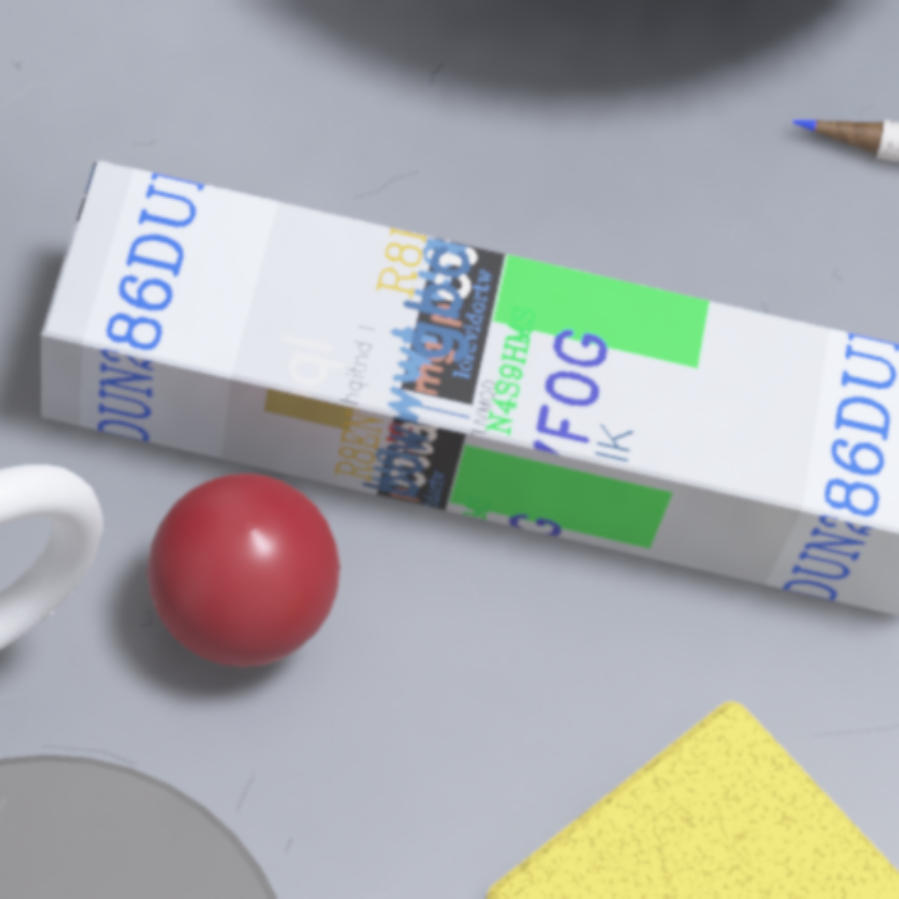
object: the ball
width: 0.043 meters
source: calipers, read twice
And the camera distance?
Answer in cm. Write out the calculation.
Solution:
True size = 4.3 cm (your figure)
Opposite edges: (148, 570), (339, 570)
Size in pixels = 339 - 148 = 191 px
Focal length ≈ 2970 px
Depth = focal length · true size / size in pixels = 2970 · 4.3 / 191 = 66.9 cm
